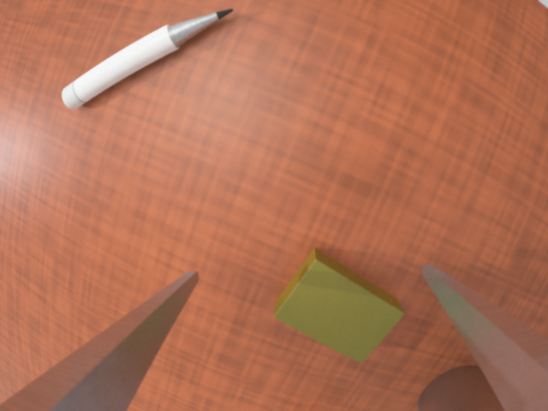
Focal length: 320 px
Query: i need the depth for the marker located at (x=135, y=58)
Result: ~147 millimeters
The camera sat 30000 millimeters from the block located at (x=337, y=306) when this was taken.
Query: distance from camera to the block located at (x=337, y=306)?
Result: 30000 millimeters can't be right. It looks like about 154 millimeters.
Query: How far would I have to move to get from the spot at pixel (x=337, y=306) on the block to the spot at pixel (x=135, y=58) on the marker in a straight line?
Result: ~165 millimeters
